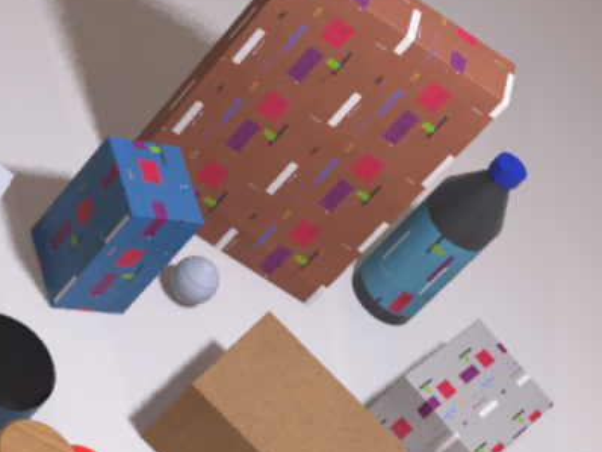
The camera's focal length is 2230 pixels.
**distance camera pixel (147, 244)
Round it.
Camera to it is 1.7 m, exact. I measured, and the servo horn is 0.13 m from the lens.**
1.7 m

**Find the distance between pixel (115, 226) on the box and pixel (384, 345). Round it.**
0.4 m

